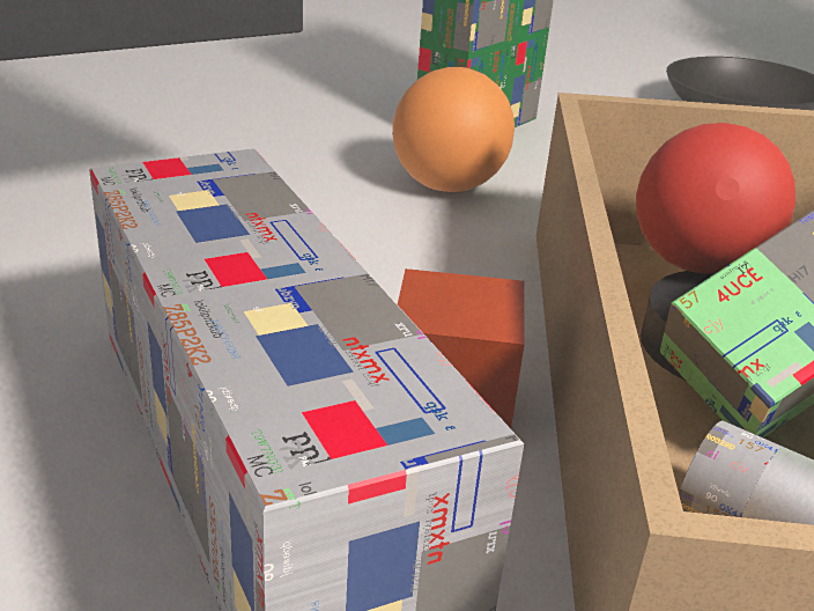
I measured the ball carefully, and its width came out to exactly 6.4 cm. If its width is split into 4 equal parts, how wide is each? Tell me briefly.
That would be 1.6 cm.
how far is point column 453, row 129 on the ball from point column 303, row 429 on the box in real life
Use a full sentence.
Between point column 303, row 429 on the box and point column 453, row 129 on the ball, the distance is 30.1 cm.
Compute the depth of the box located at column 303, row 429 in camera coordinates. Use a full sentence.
The distance between the lens and the box located at column 303, row 429 is 22.5 cm.
